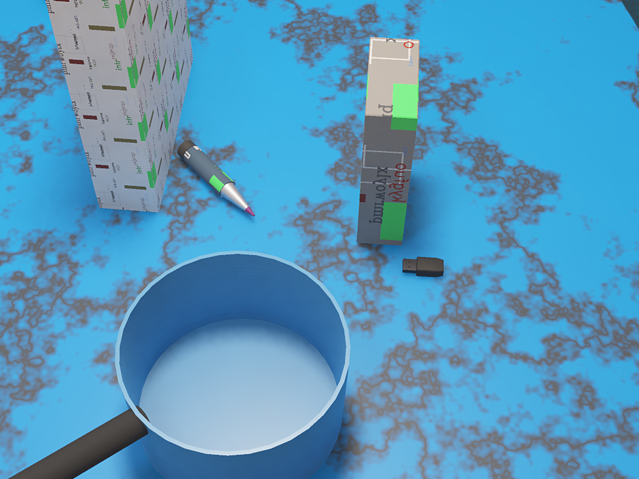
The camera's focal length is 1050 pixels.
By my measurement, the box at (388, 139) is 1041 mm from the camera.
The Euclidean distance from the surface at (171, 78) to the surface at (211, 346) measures 328 mm.
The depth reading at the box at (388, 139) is 1041 mm.
